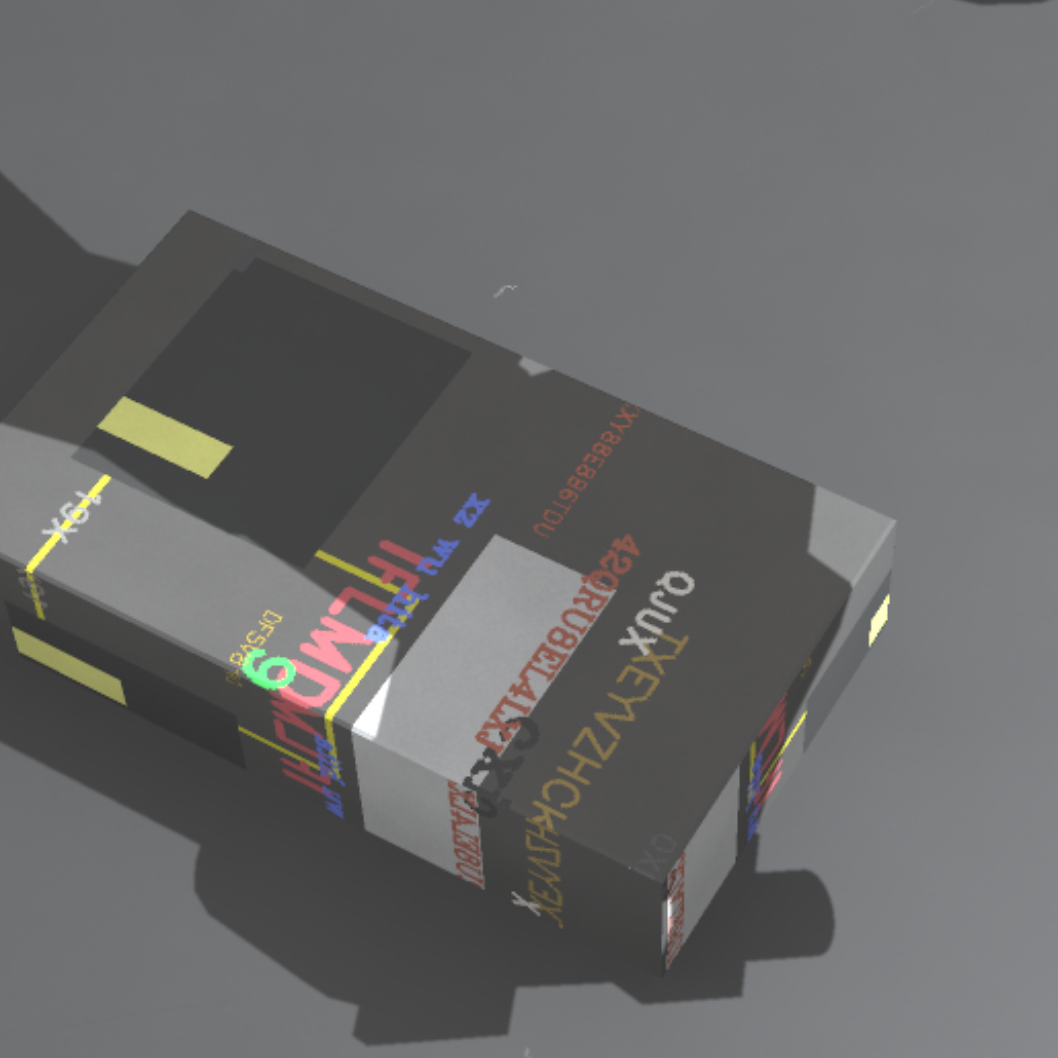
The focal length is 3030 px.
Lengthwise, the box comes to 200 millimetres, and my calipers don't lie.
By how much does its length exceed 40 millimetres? 160 millimetres.
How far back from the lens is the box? 680 millimetres.
